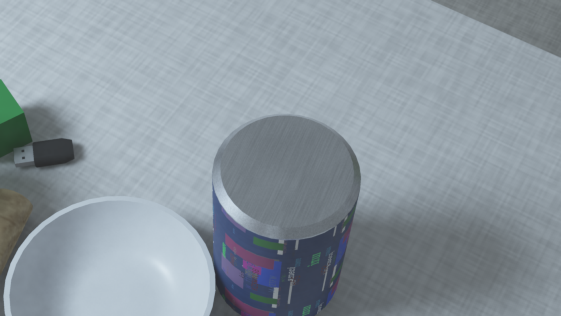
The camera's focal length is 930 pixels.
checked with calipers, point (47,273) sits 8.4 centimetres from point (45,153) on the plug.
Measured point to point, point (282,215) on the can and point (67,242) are 15.4 centimetres apart.
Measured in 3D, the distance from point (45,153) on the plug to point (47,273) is 8.4 centimetres.
